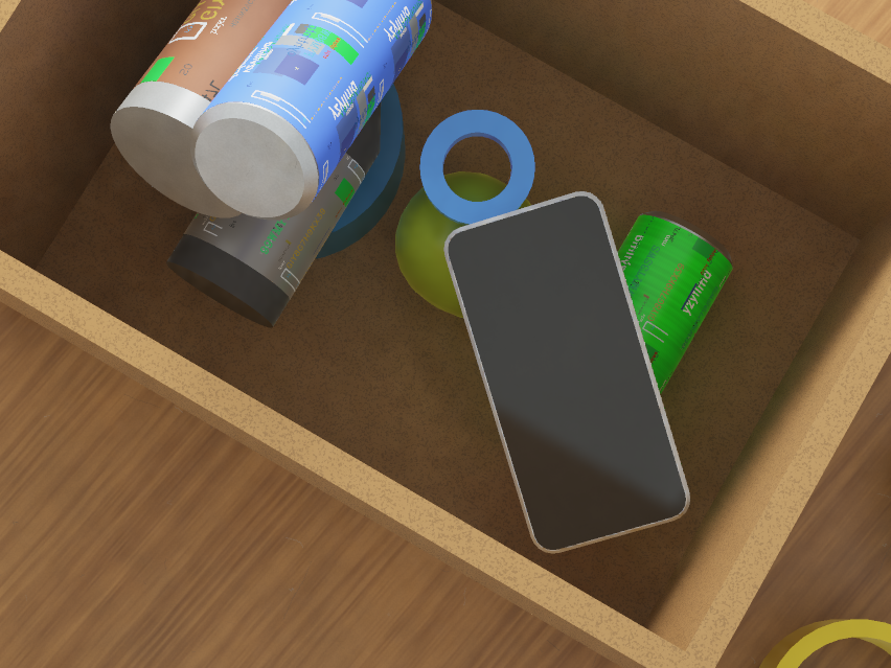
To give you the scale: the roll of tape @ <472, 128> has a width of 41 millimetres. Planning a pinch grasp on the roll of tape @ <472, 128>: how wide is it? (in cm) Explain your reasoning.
Physical size ≈ 4.1 cm (your figure)
No estimate is needed, so the answer is 4.1 cm.
